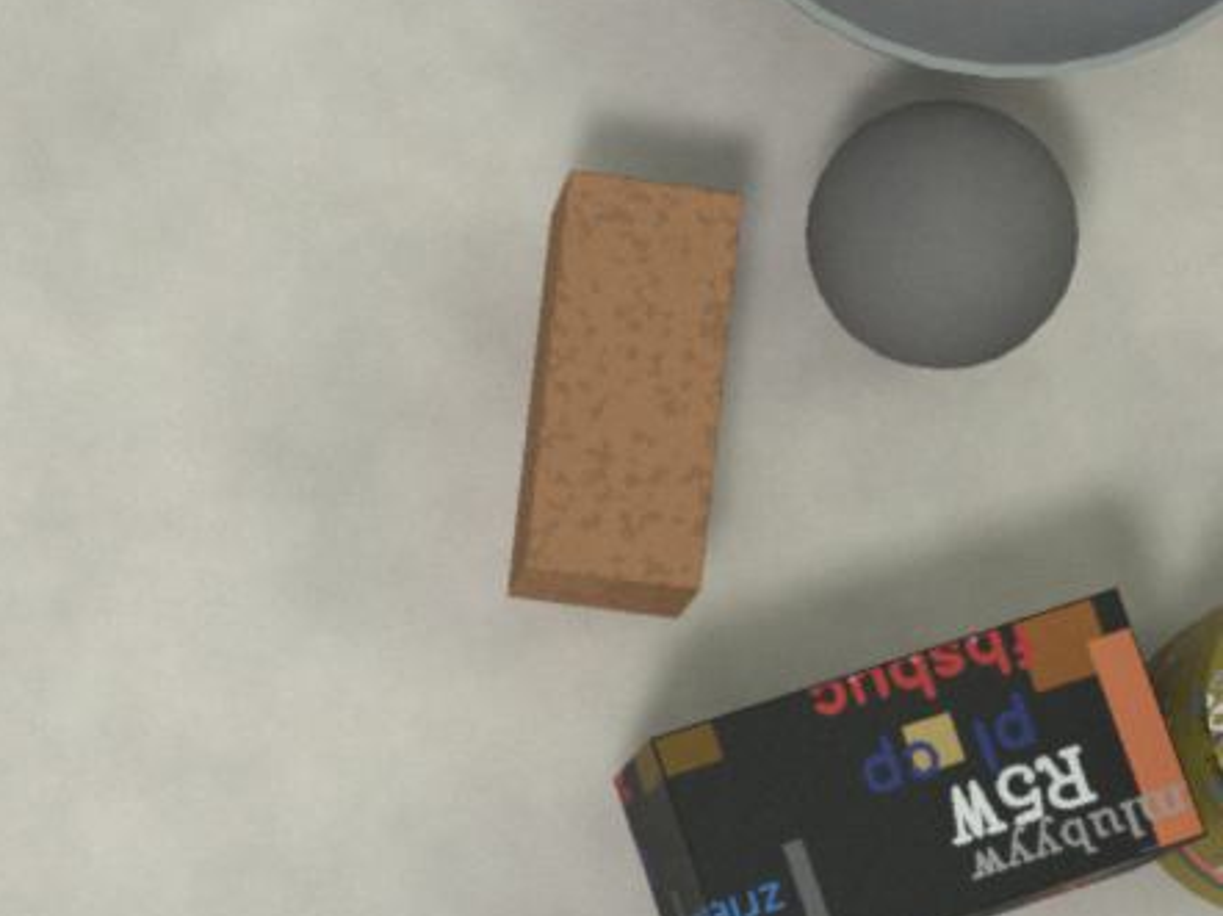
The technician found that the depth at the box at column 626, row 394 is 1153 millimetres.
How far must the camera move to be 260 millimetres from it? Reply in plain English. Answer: It works out to 893 millimetres.
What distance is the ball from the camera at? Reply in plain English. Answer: The depth is 1147 millimetres.
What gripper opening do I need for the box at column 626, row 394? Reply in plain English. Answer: 46 millimetres wide.
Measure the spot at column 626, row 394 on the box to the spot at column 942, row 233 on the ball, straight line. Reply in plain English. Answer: Straight line: 85 millimetres.
